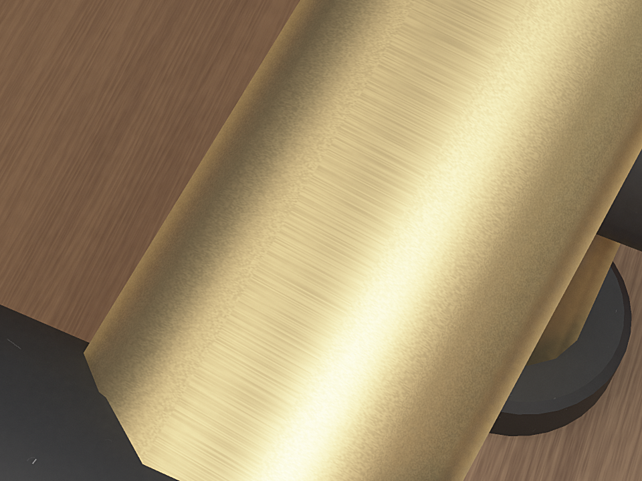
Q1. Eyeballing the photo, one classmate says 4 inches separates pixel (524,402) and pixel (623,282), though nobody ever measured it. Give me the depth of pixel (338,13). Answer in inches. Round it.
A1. 8 inches.

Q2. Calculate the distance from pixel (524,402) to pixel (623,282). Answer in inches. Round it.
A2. 3 inches.

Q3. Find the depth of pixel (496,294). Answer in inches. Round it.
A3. 7 inches.

